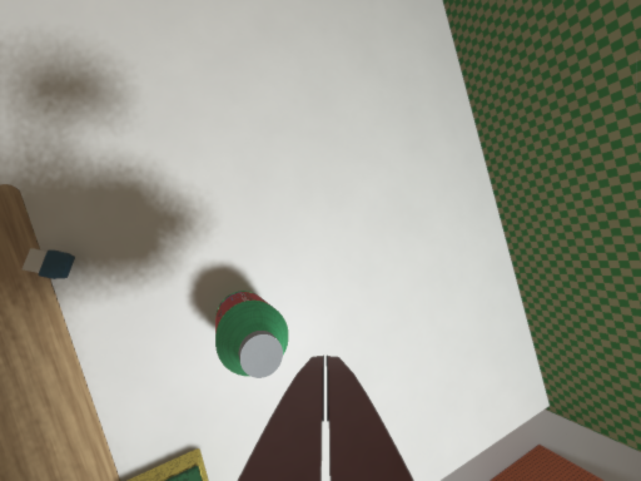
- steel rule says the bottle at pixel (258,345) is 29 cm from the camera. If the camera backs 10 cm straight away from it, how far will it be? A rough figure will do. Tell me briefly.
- That would be 39 cm.
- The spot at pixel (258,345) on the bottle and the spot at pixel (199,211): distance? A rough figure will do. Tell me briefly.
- I get 29 cm.
